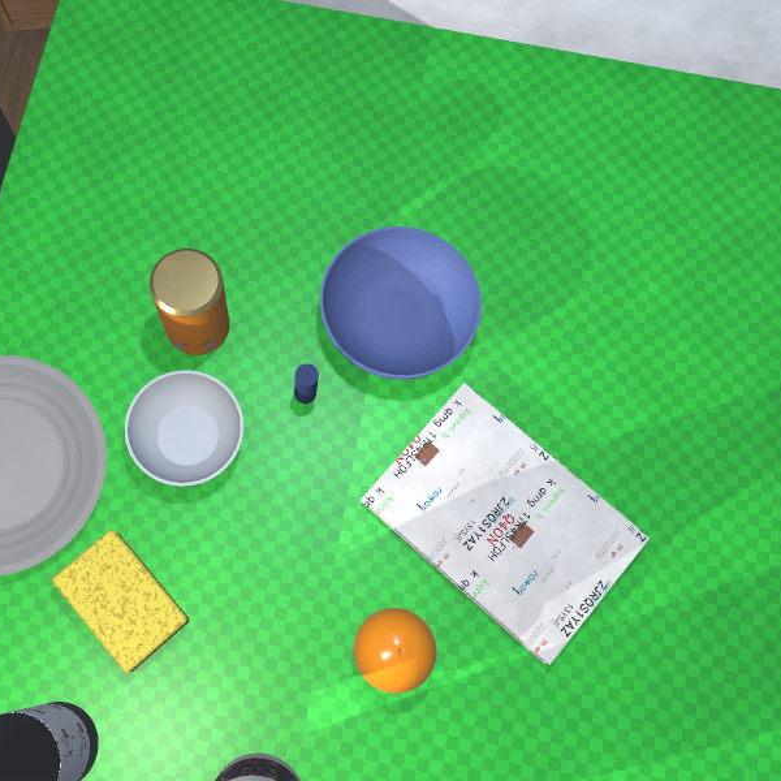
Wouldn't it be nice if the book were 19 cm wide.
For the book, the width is 16 cm.
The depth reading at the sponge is 85 cm.
